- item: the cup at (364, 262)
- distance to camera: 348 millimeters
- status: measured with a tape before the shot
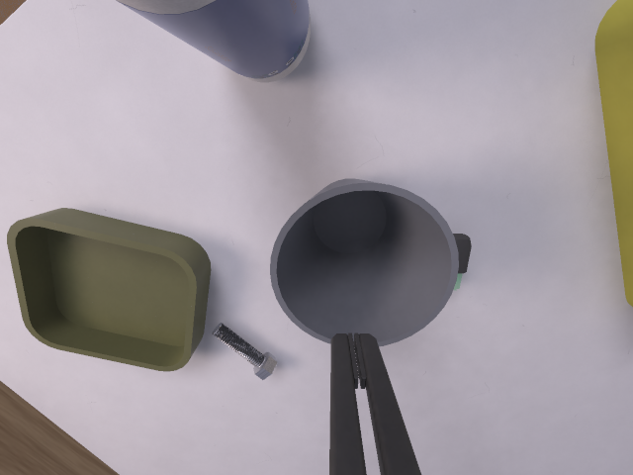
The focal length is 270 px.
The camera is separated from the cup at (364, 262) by 348 millimeters.
